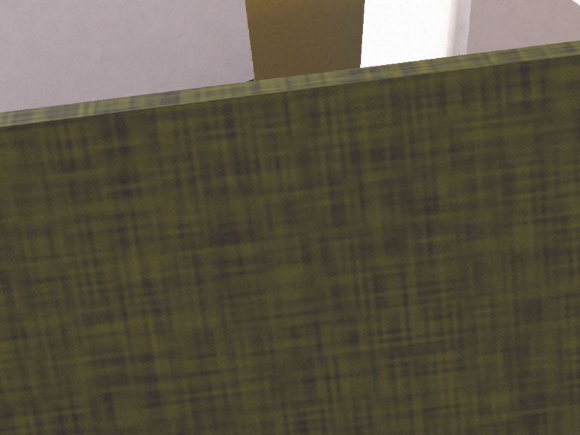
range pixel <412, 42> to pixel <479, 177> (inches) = 15.1
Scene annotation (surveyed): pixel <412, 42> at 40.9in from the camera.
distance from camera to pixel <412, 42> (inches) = 40.9
